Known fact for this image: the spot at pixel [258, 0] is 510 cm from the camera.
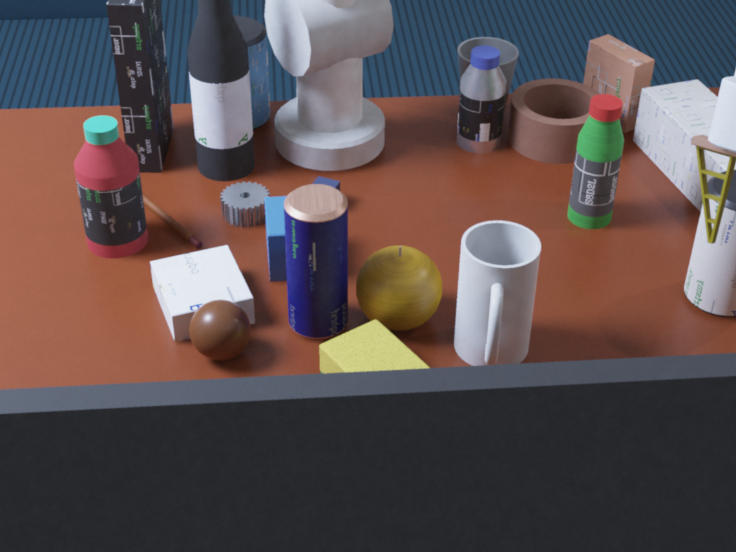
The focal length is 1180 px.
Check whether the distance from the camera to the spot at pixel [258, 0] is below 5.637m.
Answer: yes
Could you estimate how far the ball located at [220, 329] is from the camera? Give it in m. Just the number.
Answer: 1.383
